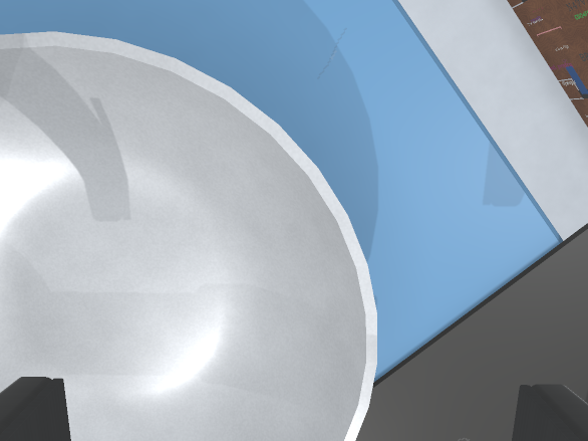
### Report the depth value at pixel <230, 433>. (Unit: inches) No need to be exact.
About 6 inches.

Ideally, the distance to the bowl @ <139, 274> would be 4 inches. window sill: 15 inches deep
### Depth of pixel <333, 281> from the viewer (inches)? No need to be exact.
About 5 inches.

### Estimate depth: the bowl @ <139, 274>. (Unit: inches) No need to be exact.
About 6 inches.

